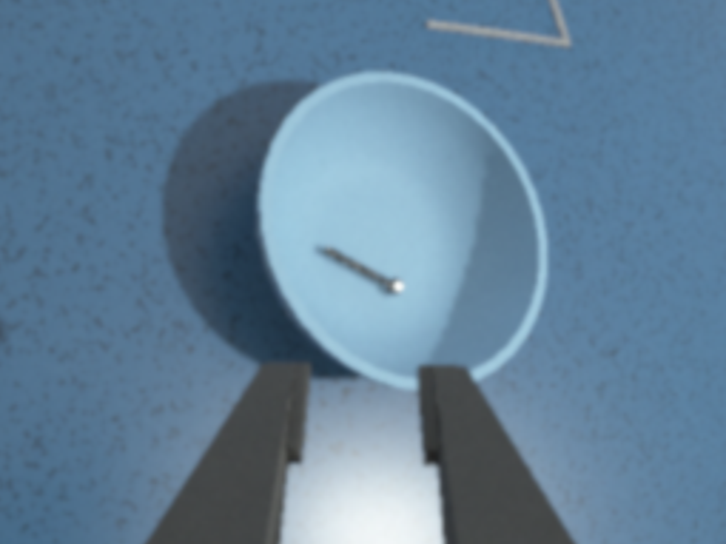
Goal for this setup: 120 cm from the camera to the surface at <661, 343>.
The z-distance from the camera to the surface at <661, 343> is 28.7 cm.
